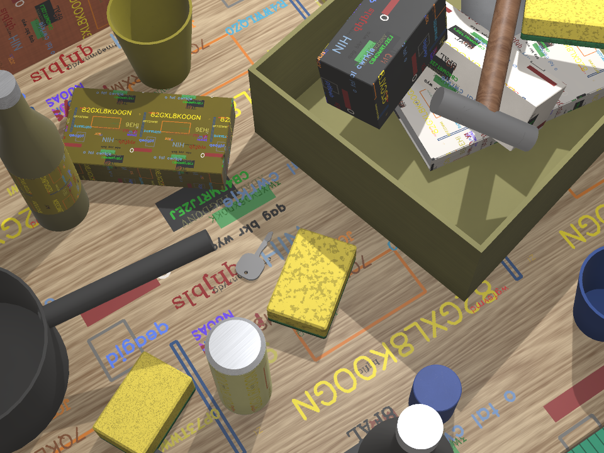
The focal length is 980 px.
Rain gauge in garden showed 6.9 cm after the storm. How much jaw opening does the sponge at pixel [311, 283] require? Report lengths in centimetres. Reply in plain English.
I'd estimate 6.5cm.

